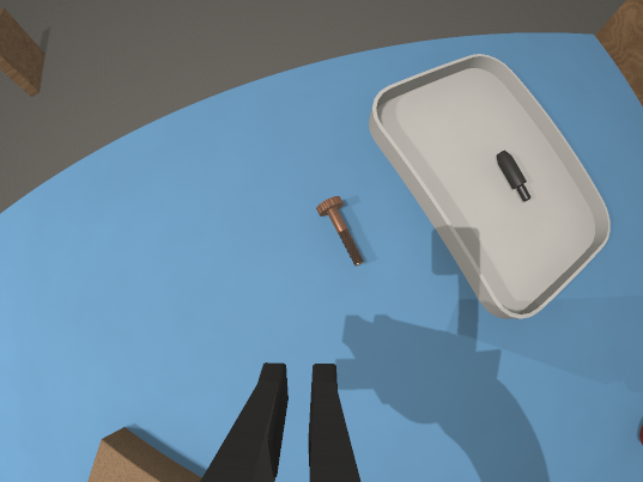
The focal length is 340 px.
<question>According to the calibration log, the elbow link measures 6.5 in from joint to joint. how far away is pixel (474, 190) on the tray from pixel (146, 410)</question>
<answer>About 12.4 in</answer>
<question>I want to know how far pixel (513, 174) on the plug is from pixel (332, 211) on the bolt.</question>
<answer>About 6 in</answer>
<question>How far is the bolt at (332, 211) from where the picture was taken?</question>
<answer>About 9.3 in</answer>
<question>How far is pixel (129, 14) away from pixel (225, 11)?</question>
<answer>About 21.5 in</answer>
